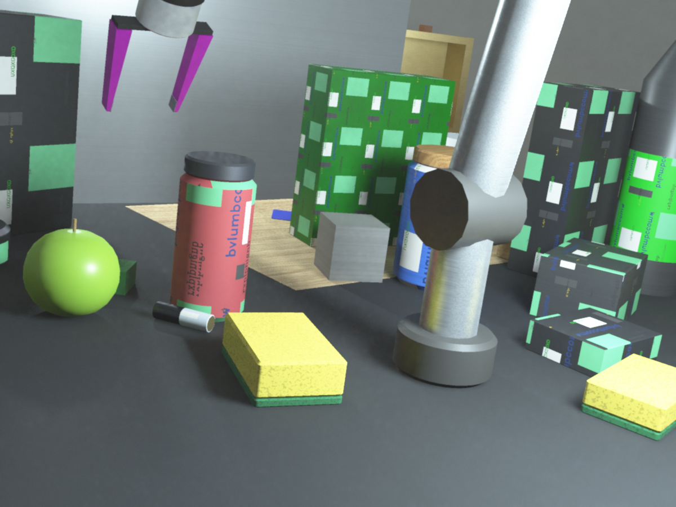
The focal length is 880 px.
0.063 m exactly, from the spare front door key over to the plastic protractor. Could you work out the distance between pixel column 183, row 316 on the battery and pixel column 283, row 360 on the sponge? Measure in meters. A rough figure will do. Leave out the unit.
0.15
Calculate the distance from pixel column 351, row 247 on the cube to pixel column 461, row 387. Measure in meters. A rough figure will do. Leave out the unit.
0.26
